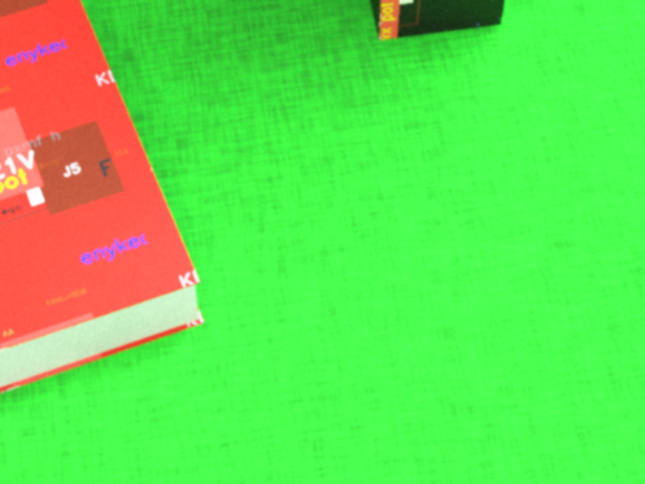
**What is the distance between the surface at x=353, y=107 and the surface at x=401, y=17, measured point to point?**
Looks like 4.5 centimeters.

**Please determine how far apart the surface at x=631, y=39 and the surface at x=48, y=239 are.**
My estimate is 27.3 centimeters.

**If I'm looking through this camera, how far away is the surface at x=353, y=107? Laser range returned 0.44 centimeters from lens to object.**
I think there's been a mix-up: it looks like 72.7 centimeters, not 0.44 centimeters.

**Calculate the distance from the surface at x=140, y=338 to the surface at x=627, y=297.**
Approximately 19.2 centimeters.

